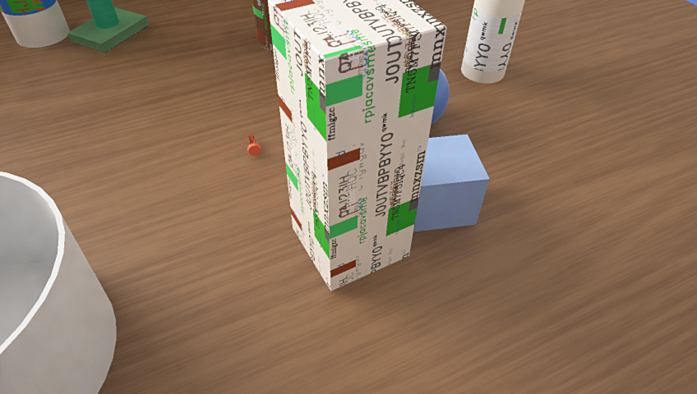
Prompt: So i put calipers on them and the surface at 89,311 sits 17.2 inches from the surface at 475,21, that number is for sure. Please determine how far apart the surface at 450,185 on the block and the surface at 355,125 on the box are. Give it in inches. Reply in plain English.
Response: It comes to 5.2 inches.

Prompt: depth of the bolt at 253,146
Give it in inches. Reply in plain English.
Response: Depth: 18 inches.

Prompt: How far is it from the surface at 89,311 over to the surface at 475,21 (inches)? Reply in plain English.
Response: I get 17.2 inches.

